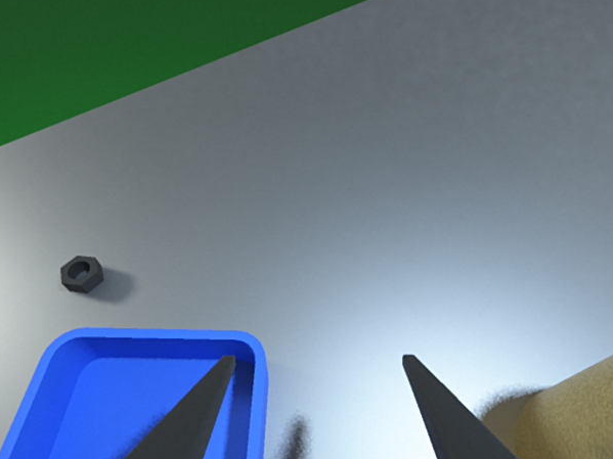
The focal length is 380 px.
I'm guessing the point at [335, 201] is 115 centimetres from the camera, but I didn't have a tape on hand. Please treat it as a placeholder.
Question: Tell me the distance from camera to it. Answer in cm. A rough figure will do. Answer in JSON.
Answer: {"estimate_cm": 28}

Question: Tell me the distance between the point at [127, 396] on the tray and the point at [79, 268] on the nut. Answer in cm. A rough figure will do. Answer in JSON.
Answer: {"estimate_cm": 9}

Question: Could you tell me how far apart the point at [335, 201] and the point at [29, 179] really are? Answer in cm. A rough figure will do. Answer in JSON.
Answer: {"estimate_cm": 22}

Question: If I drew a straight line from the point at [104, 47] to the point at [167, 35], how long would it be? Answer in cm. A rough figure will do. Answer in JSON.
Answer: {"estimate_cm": 34}

